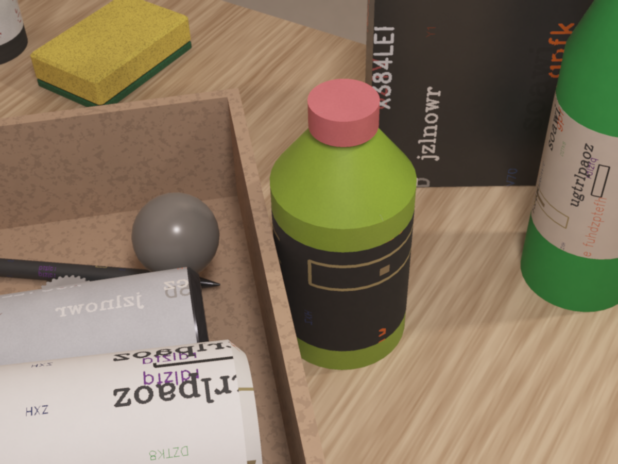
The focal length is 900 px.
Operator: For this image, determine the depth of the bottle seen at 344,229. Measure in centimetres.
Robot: 38 centimetres
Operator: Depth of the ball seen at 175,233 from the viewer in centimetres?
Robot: 42 centimetres
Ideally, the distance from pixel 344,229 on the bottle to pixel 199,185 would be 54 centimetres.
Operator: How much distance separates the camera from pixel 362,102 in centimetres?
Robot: 37 centimetres
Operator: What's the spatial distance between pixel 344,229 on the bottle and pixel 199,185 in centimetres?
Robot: 17 centimetres
